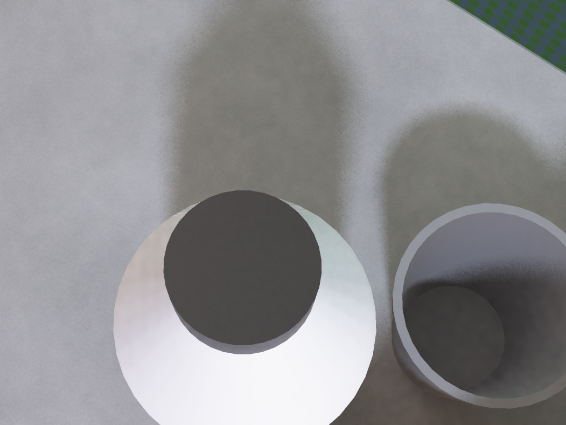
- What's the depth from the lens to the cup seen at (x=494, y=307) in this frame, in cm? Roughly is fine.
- 40 centimetres
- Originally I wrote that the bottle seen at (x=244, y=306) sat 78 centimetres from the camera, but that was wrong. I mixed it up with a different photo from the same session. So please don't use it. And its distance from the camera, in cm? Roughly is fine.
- 19 centimetres
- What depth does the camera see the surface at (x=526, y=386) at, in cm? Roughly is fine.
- 33 centimetres
